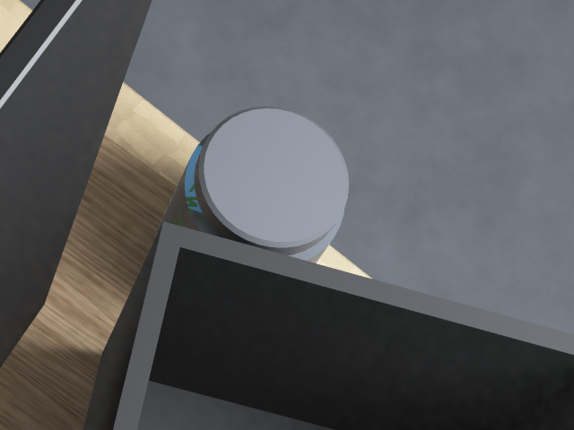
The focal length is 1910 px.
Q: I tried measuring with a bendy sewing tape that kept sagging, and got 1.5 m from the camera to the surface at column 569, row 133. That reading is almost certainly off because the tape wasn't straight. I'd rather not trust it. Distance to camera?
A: Approx. 1.91 m.
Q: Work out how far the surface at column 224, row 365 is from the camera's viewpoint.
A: Approx. 0.89 m.
